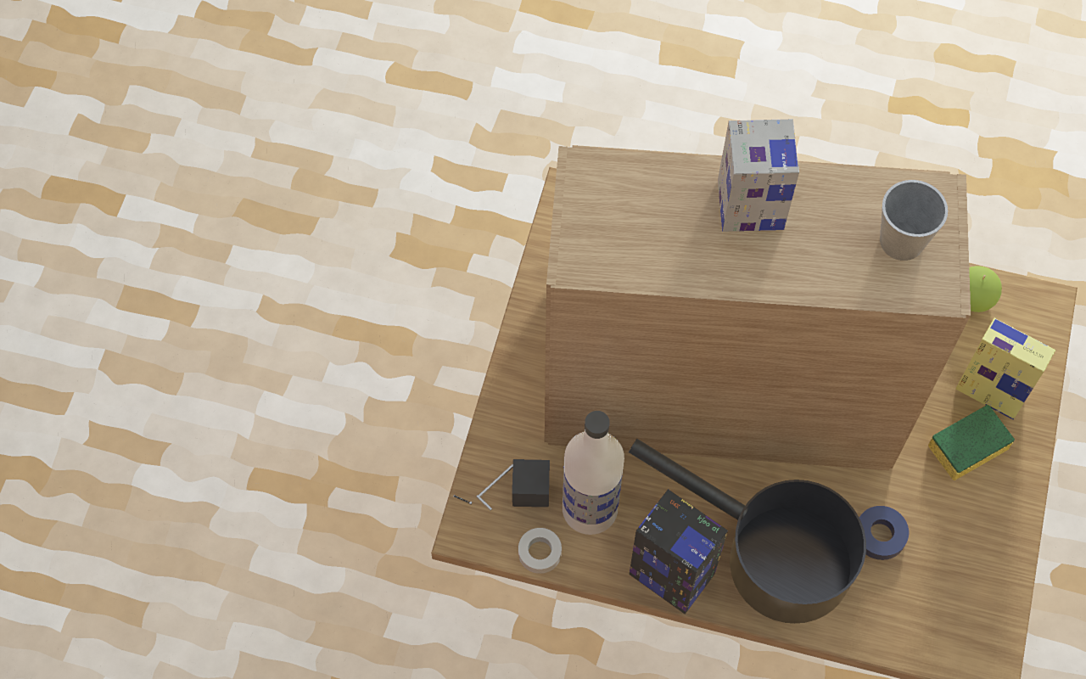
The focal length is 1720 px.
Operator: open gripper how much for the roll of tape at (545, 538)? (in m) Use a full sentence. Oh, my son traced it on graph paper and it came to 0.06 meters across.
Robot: Width-wise, the roll of tape at (545, 538) comes in at 0.06 meters.
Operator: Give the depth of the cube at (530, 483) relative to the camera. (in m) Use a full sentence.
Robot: The camera sees the cube at (530, 483) at a depth of 2.44 meters.
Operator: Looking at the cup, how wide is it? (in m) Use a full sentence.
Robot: The width across the cup works out to 0.08 meters.
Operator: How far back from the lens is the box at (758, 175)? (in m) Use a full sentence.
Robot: The z-distance from the camera to the box at (758, 175) is 1.99 meters.
